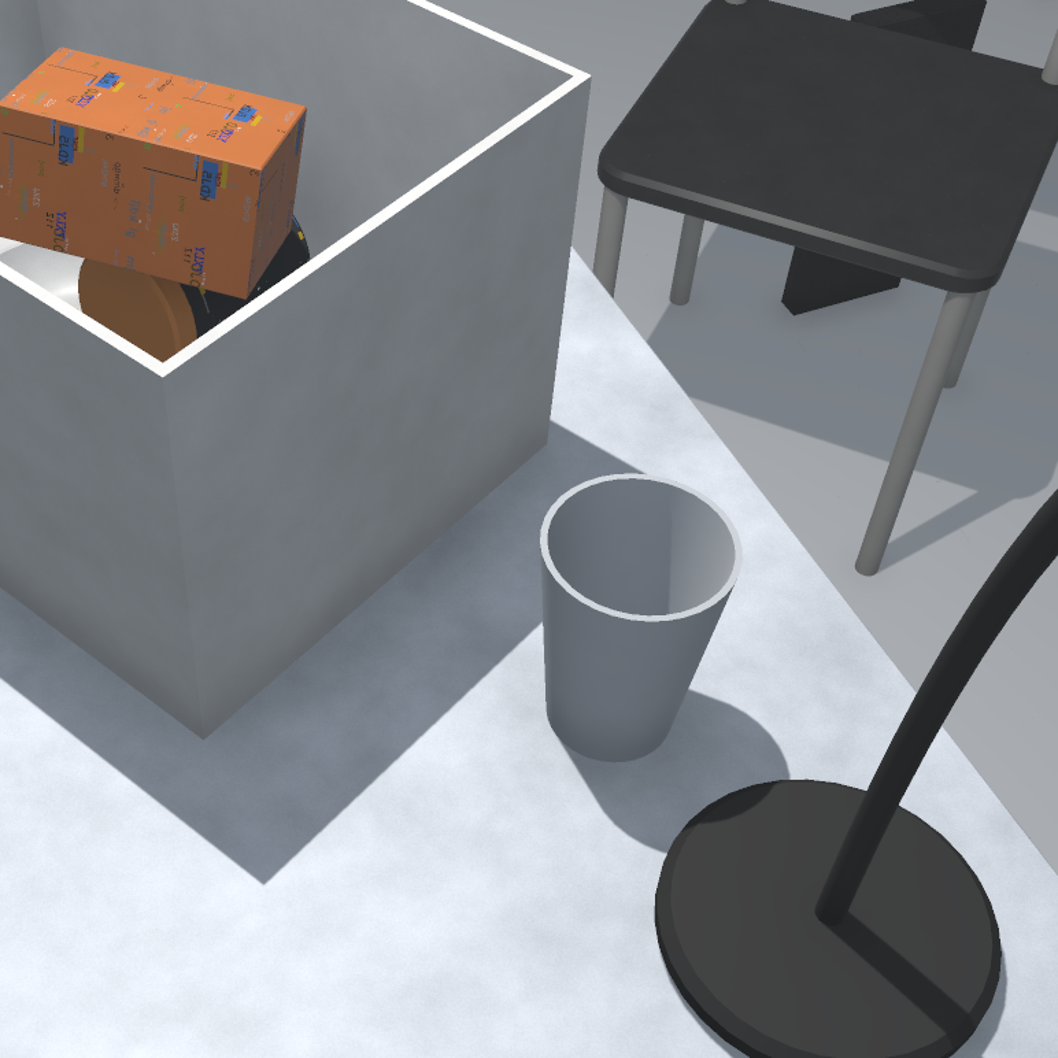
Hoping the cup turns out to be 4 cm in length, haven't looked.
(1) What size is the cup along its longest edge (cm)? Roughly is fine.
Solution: Around 13 cm long.
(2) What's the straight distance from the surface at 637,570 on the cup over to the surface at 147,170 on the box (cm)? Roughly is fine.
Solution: Around 29 cm.
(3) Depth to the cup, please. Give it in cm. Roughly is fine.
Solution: It's roughly 76 cm from the lens.
